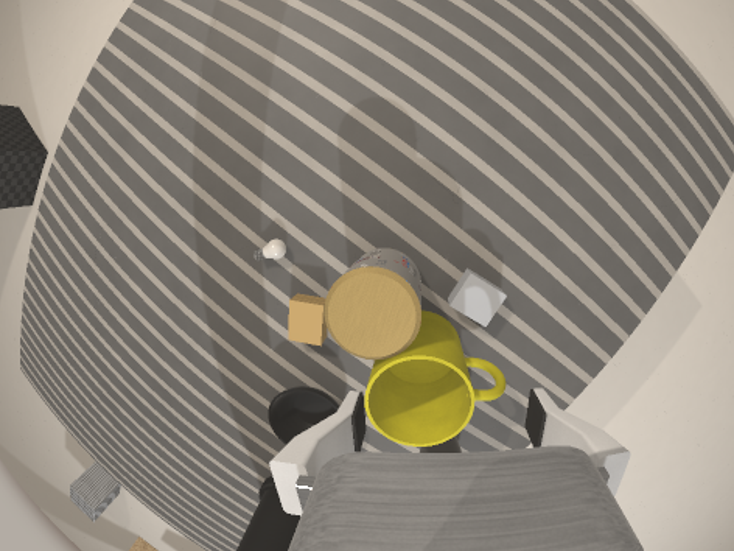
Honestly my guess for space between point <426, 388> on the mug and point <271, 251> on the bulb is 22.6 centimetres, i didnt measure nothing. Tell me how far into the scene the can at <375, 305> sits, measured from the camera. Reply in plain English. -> Along the camera's viewing axis, the can at <375, 305> is 25.8 centimetres out.
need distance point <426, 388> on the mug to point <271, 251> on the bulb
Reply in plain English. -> The 3D distance between point <426, 388> on the mug and point <271, 251> on the bulb comes to 21.9 centimetres.
